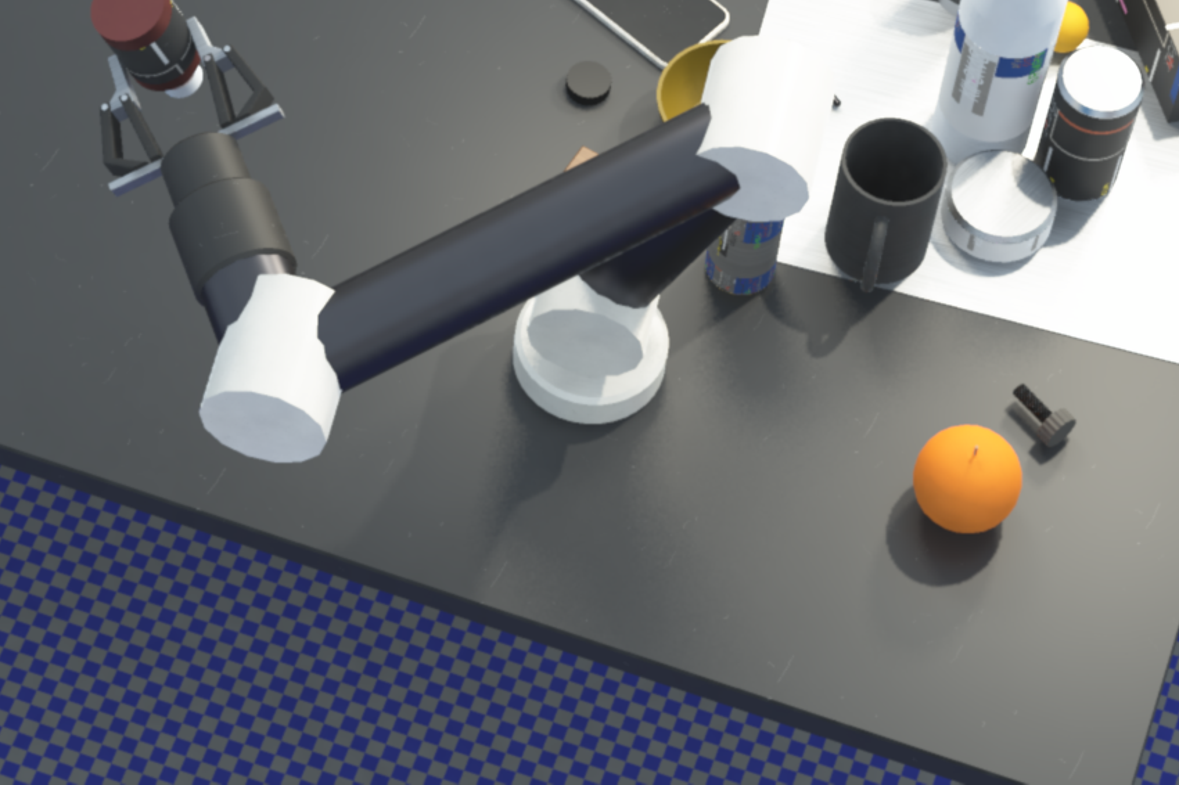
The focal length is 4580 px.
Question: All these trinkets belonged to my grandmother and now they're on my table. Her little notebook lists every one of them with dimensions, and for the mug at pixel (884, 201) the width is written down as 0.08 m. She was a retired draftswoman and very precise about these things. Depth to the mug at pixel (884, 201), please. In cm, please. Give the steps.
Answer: Physical size ≈ 8.0 cm (from the question)
Edge pixels: (833, 192), (934, 217)
Size in pixels = √((934 − 833)² + (217 − 192)²) = 104 px
Depth = focal length × physical size ÷ size in pixels = 4580 × 8.0 ÷ 104 = 352.3 cm
